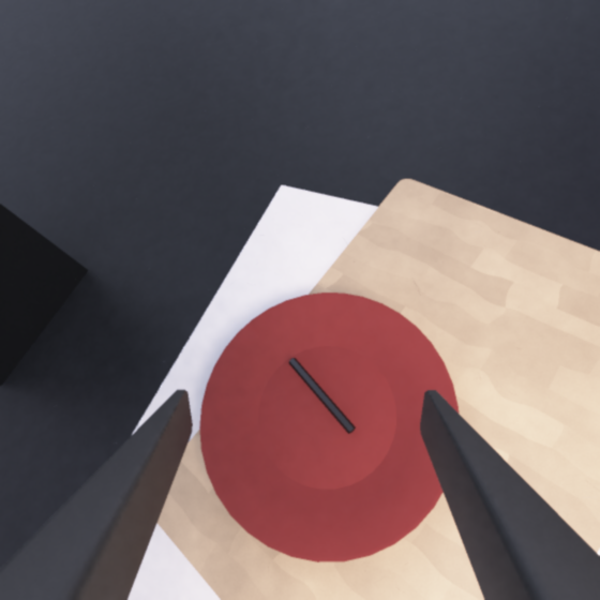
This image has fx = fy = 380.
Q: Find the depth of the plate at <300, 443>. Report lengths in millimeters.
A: about 303 millimetres
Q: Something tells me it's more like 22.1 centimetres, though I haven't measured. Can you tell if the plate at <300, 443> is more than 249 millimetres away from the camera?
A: yep
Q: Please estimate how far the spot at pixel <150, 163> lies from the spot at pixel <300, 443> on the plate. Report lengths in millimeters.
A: about 2020 millimetres
